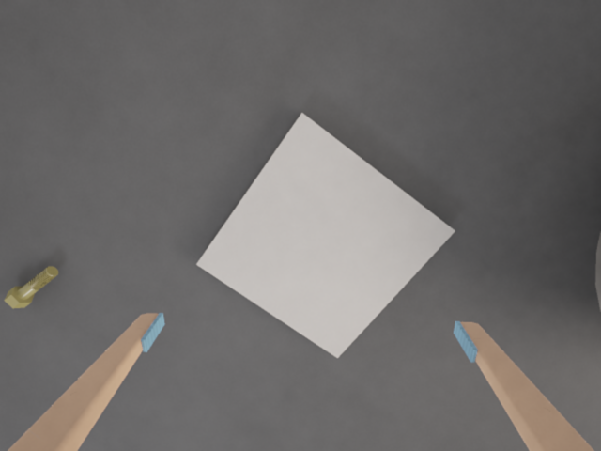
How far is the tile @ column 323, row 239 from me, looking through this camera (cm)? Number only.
15.3
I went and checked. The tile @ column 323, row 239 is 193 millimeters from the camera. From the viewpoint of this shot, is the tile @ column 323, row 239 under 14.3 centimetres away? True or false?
false
